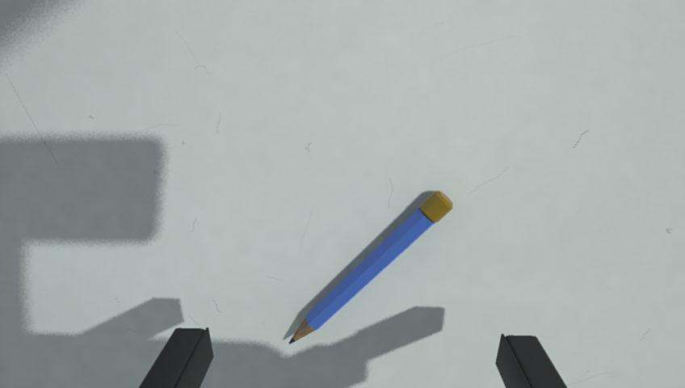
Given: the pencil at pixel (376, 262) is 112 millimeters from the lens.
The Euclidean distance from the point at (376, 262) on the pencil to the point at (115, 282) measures 93 millimeters.
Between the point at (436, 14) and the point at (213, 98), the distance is 62 millimeters.
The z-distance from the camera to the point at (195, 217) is 118 millimeters.
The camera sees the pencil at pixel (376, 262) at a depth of 112 millimeters.
